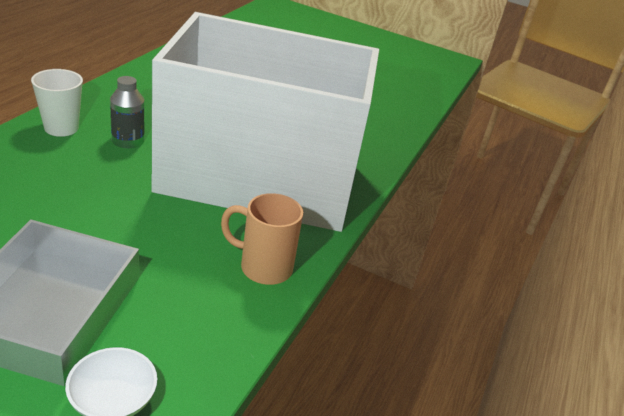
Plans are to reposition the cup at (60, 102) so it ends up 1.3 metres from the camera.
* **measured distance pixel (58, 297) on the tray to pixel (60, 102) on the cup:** 0.385 metres.
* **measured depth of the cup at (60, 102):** 1.046 metres.
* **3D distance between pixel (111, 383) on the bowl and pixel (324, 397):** 1.097 metres.
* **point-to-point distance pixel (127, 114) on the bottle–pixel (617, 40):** 2.003 metres.
